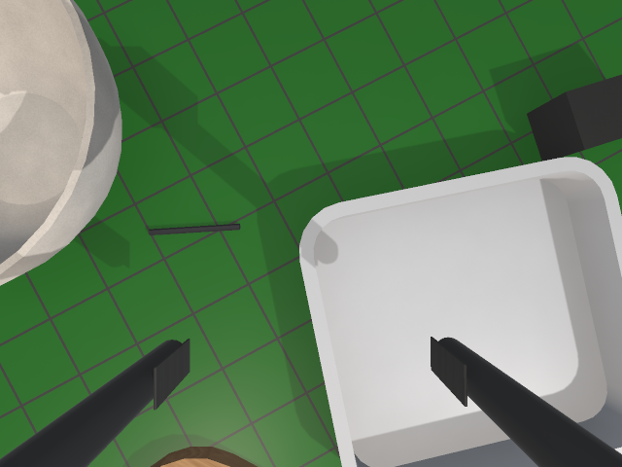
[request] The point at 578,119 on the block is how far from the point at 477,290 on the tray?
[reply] 4 in
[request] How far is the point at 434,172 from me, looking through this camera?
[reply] 7 in
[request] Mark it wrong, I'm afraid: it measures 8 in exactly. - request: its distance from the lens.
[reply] 8 in
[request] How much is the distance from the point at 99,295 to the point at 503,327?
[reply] 10 in
